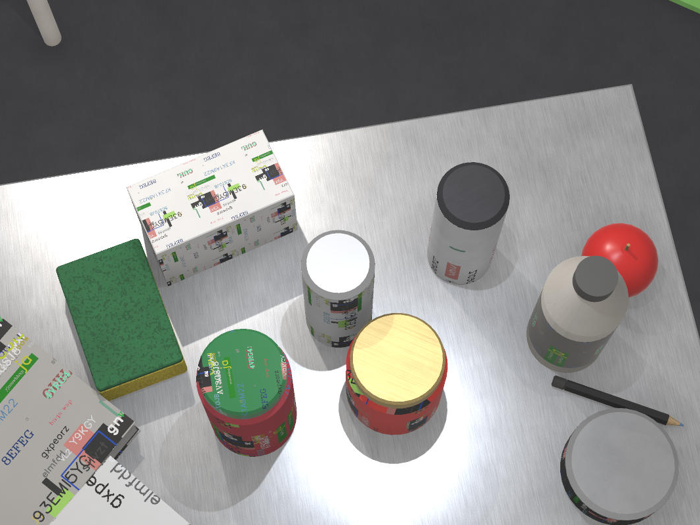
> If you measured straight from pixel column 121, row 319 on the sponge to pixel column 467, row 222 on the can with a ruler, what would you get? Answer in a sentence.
Measured point to point, pixel column 121, row 319 on the sponge and pixel column 467, row 222 on the can are 0.282 m apart.
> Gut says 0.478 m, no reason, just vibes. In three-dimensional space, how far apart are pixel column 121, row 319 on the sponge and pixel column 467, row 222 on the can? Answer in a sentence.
The vector from pixel column 121, row 319 on the sponge to pixel column 467, row 222 on the can has a length of 0.282 m.
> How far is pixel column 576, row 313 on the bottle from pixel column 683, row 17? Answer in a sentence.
The straight-line distance between pixel column 576, row 313 on the bottle and pixel column 683, row 17 is 1.316 m.
